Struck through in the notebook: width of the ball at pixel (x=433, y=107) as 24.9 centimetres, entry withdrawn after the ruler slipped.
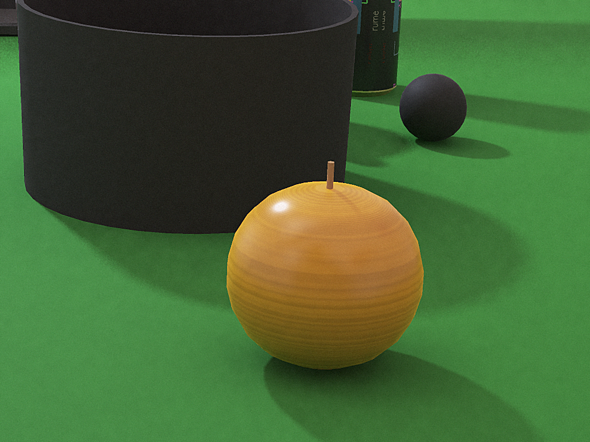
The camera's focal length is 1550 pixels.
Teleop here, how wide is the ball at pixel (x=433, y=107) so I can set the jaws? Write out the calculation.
Depth ~ 90.2 cm
Edges: (399, 107), (466, 107)
Span in pixels = 466 - 399 = 67 px
True span = depth * span in pixels / focal length = 90.2 * 67 / 1550 = 3.9 cm
